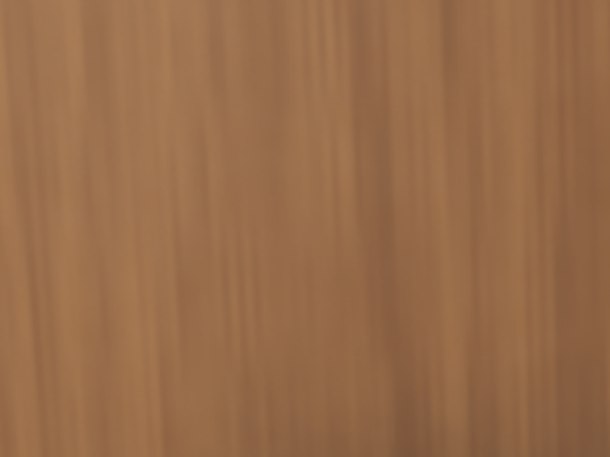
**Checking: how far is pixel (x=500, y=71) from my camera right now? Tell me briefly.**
Along the camera's viewing axis, pixel (x=500, y=71) is 135 millimetres out.

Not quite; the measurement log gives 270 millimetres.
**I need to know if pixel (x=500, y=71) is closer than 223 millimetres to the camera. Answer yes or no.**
no

